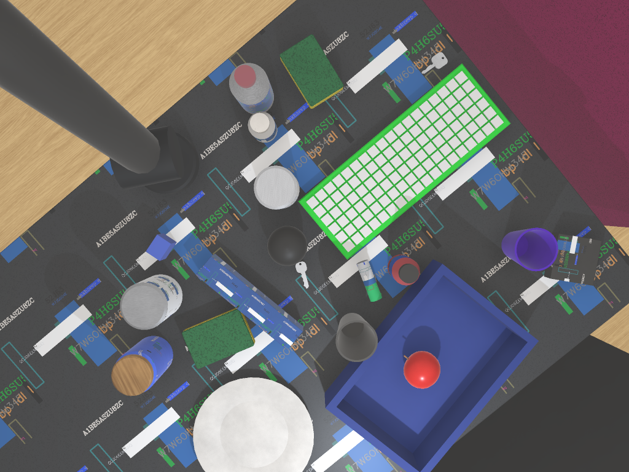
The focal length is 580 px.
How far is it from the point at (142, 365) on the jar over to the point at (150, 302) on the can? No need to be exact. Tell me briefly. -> roughly 4 inches
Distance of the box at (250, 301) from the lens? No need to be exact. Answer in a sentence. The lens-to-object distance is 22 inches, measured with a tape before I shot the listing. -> It's 22 inches away.
